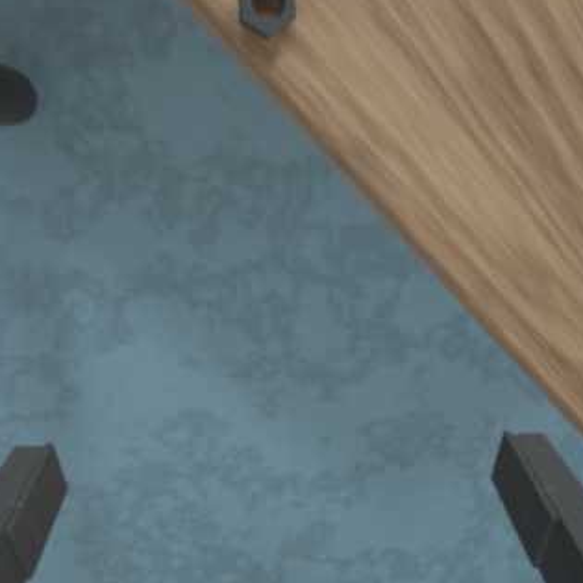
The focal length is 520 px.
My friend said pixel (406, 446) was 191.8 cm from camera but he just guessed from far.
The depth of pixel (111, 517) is 112.9 cm.
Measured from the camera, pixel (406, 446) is 123.8 cm away.
